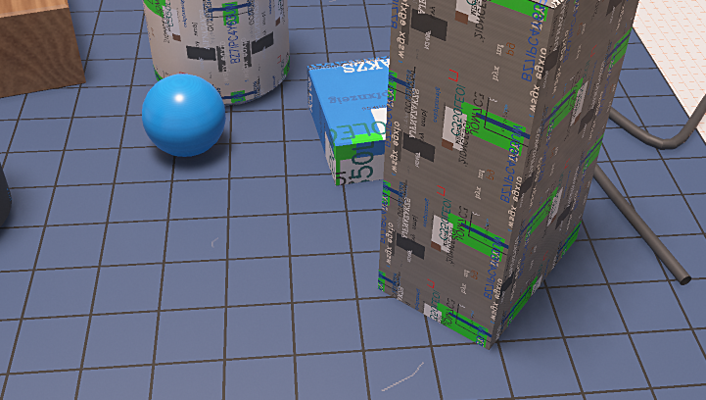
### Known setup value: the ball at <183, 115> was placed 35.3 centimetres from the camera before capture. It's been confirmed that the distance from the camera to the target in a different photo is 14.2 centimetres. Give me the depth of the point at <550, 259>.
32 centimetres

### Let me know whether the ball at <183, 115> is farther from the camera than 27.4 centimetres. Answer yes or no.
yes

